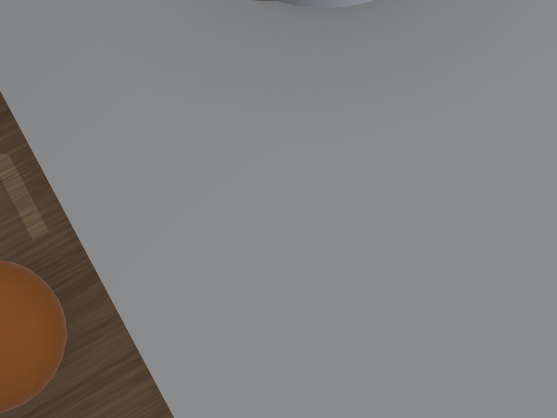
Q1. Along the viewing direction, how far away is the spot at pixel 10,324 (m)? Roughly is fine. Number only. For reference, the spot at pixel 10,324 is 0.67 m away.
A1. 0.67

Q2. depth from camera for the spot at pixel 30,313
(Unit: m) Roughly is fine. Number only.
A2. 0.68

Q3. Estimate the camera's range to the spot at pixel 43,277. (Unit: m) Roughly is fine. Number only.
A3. 0.78

